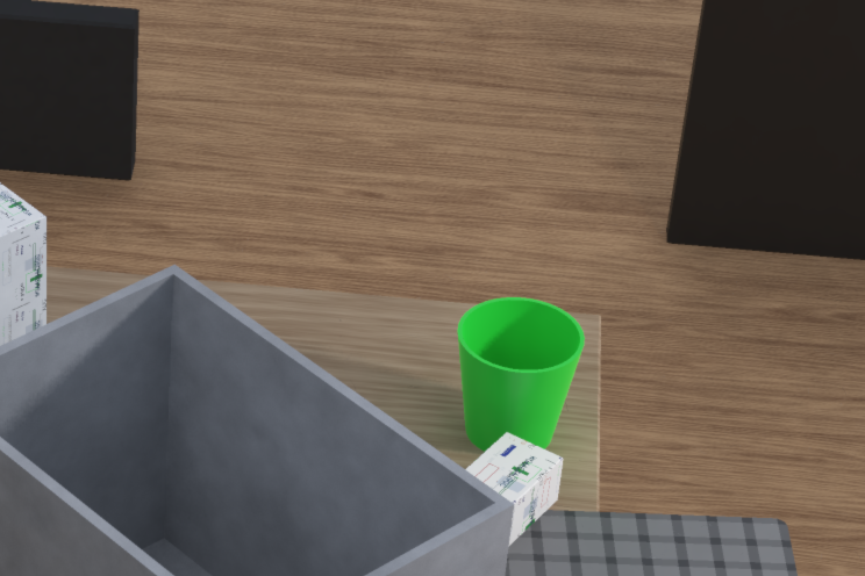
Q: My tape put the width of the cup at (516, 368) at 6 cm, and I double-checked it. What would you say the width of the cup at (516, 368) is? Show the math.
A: True size = 6.0 cm (your figure)
Answer: 6.0 cm
